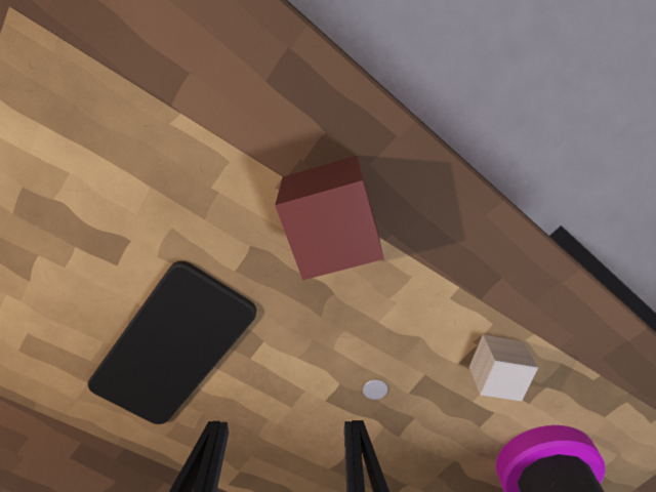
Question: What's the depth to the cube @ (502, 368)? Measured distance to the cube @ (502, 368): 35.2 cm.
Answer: 35.2 cm

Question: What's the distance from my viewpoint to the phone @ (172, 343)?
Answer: 37.3 cm

